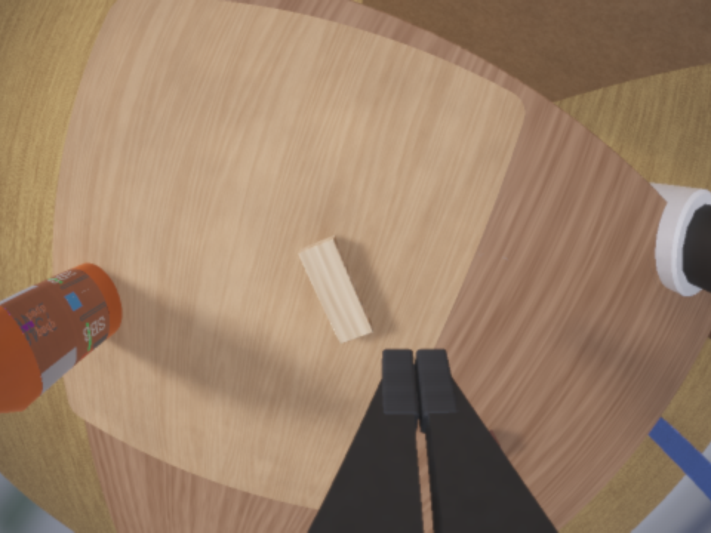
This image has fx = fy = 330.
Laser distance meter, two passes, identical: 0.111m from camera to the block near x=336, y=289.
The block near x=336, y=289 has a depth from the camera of 0.111m.
